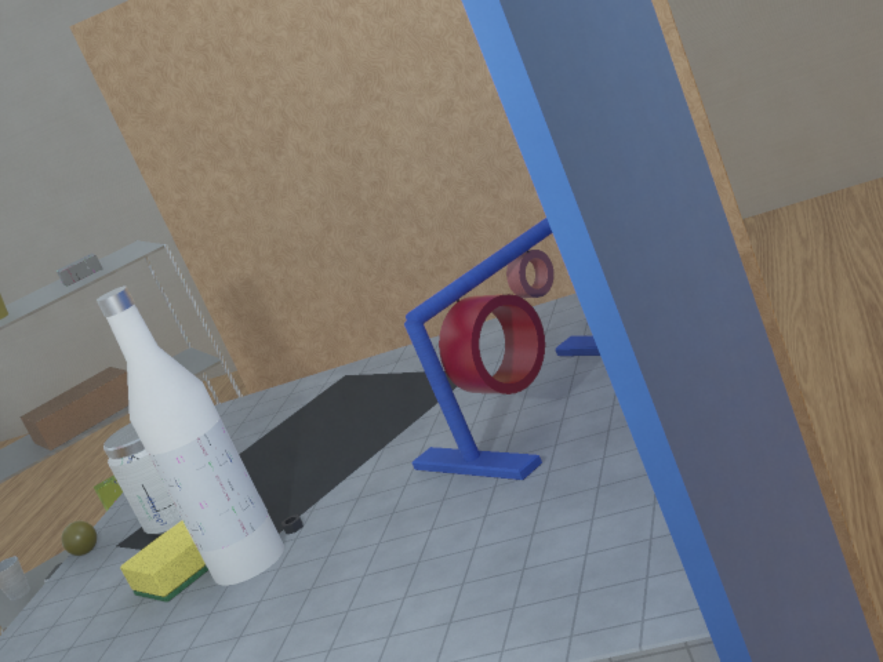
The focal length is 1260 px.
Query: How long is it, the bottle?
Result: about 12 in
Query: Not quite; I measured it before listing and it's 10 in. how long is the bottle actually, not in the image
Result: 10 in
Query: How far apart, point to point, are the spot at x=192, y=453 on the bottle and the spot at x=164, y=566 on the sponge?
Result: about 4.6 in
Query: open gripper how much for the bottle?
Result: about 2.5 in
